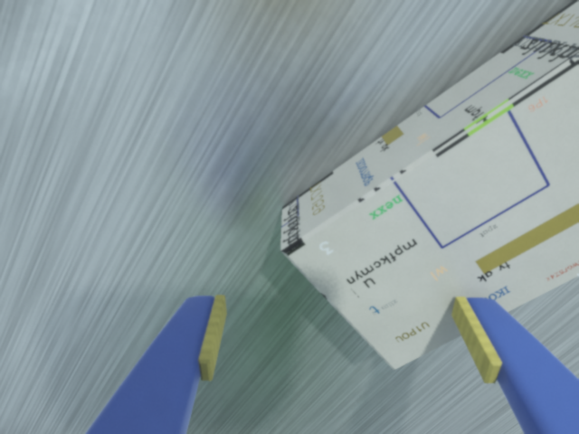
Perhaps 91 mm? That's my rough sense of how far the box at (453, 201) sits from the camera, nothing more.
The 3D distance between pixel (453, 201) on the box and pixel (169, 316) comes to 88 mm.
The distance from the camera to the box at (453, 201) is 82 mm.
